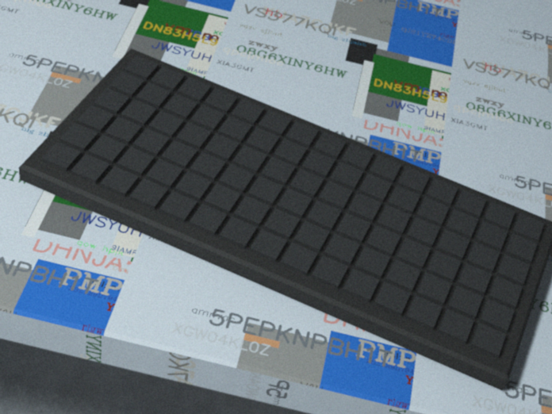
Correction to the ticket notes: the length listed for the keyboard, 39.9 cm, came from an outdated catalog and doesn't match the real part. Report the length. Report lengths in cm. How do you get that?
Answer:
Distance from the camera: about 58.6 cm
Endpoints: (74, 108), (531, 308)
Apparent span = sqrt((531 - 74)^2 + (308 - 108)^2) = 499 px
Focal length: about 990 px
Actual span = distance from the camera * apparent span / focal length = 58.6 * 499 / 990 = 29.5 cm
